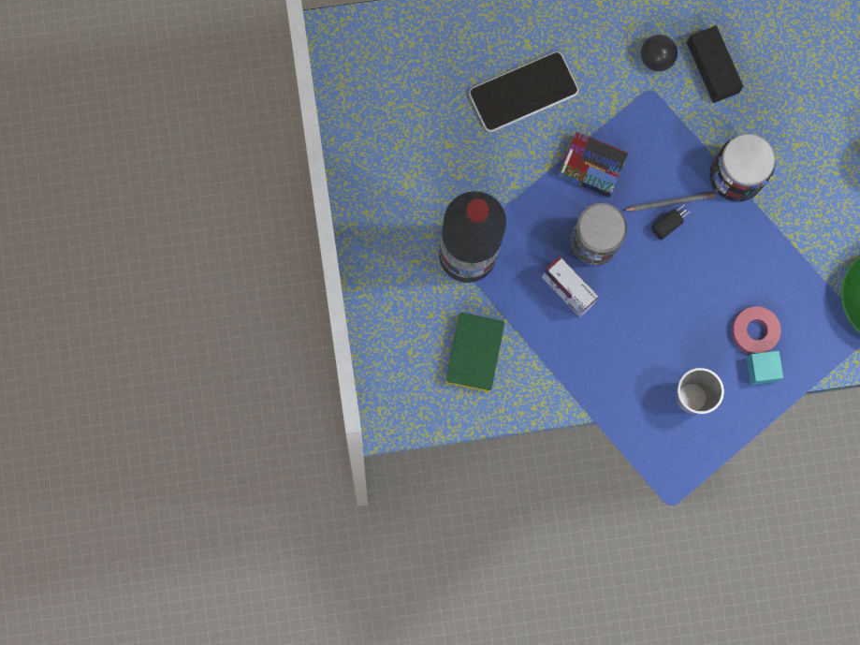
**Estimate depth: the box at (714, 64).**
3 m or so.

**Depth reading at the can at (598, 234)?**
2.88 m from the camera.

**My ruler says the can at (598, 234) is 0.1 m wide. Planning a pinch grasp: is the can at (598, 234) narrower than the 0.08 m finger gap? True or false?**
false

